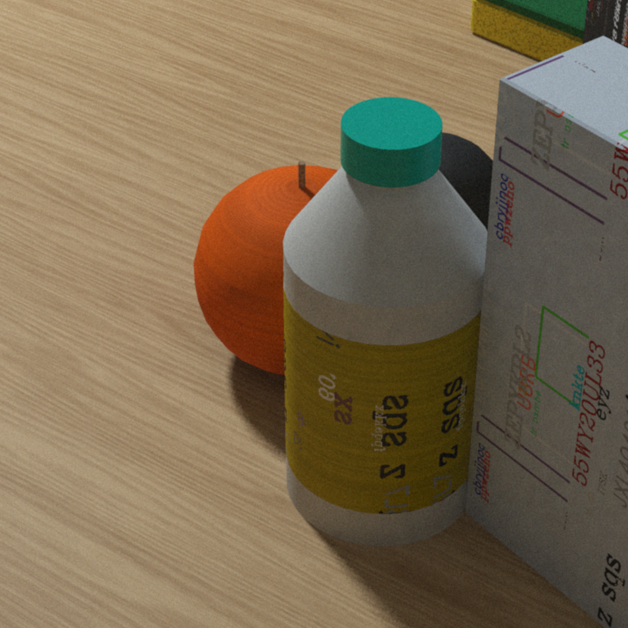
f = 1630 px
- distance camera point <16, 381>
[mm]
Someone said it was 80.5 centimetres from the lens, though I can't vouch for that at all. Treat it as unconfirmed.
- 609 millimeters.
